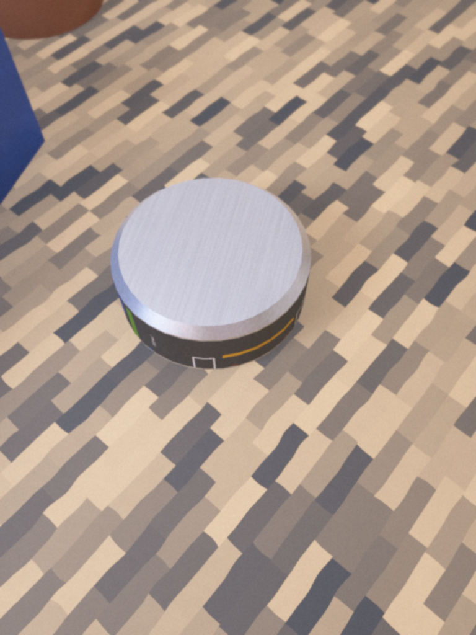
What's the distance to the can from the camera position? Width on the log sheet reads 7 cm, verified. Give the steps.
Physical size = 7.0 cm (from the question)
Edges: (121, 303), (308, 241)
Apparent size = sqrt((308 - 121)^2 + (303 - 241)^2) = 197 px
Focal length ≈ 550 px
Distance from the camera = focal length * physical size / apparent size = 550 * 7.0 / 197 = 19.5 cm
